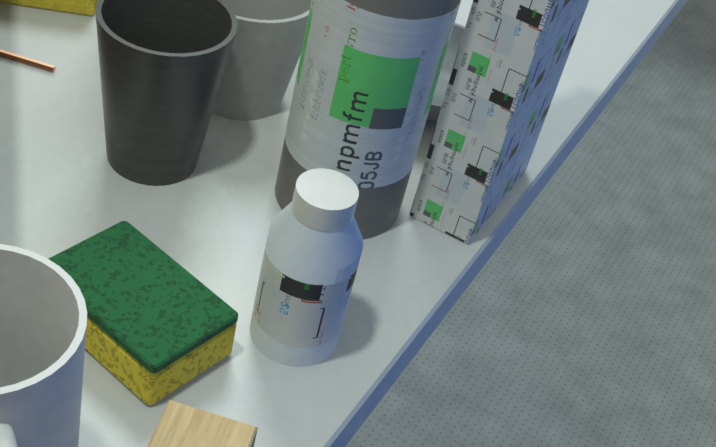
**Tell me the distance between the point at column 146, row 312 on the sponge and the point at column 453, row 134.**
8 inches.

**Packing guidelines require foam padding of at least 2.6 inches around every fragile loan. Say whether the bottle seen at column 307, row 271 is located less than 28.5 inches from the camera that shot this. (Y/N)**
Y.

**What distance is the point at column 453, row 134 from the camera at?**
26.2 inches.

